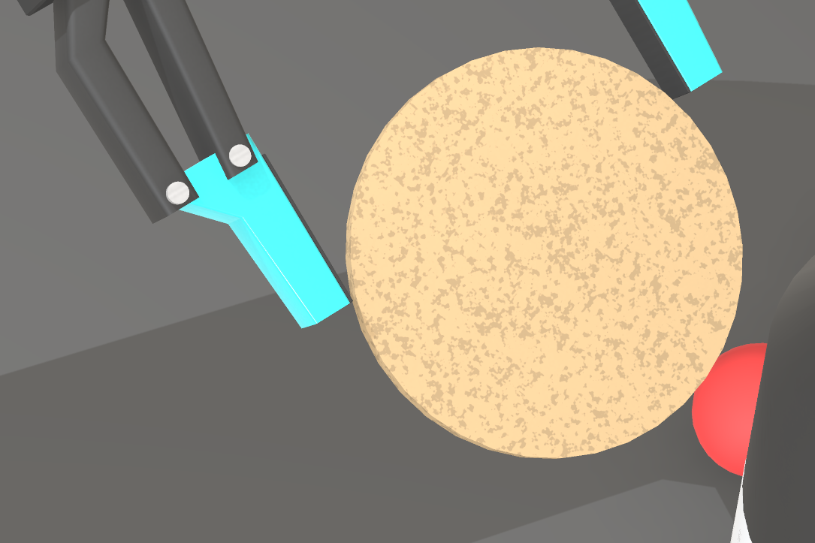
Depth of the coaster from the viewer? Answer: ~73 cm
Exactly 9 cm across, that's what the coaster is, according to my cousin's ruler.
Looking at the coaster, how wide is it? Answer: 9 cm
